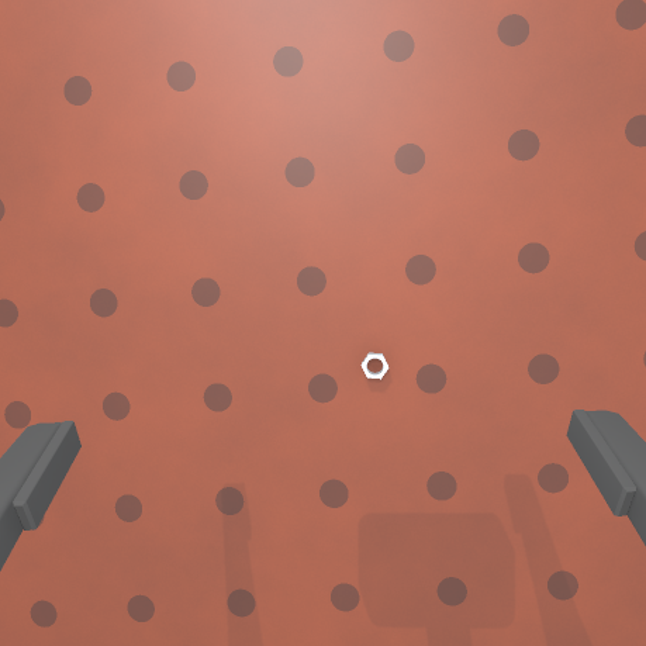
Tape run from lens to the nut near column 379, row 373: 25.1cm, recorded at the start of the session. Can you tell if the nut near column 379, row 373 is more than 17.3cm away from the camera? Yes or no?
yes

